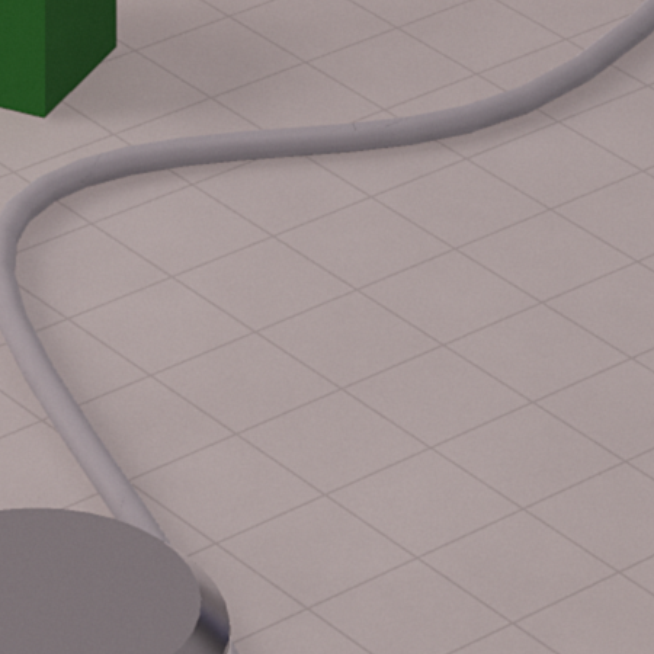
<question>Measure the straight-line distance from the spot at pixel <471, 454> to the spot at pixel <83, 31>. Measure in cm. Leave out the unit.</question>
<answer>16.7</answer>
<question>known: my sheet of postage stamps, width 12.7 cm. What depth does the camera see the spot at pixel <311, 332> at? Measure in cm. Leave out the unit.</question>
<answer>96.4</answer>
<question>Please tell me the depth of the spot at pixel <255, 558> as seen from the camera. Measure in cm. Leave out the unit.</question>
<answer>89.5</answer>
